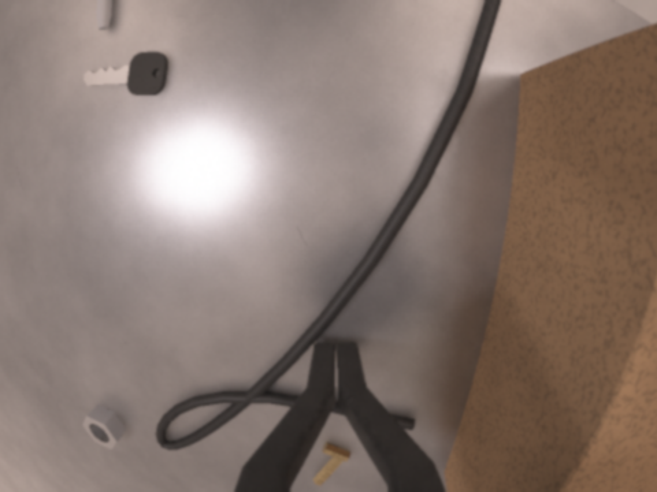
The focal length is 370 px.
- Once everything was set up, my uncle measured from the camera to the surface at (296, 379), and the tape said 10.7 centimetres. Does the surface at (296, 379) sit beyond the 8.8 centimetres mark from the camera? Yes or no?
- Yes.
